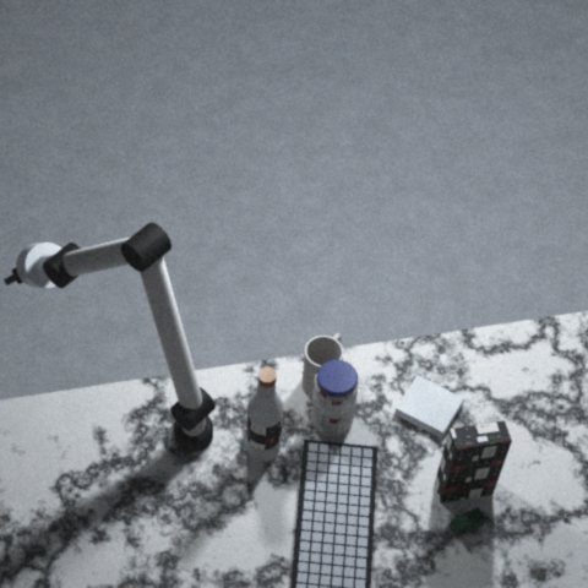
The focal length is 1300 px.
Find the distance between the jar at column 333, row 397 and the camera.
Around 2.21 m.

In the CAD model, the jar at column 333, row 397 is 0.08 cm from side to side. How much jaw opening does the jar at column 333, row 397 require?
It looks closer to 0.08 m, so I'd double-check that 0.08 cm.

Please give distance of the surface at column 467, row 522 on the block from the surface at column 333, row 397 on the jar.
Around 0.3 m.

